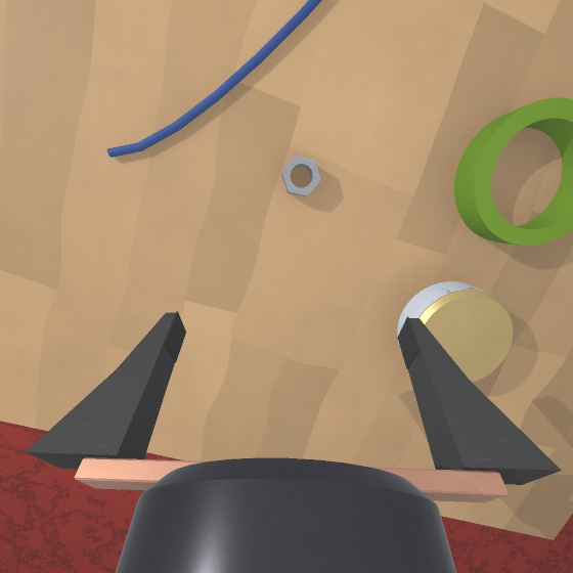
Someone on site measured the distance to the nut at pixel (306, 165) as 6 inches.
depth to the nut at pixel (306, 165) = 6 inches
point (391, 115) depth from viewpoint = 6 inches
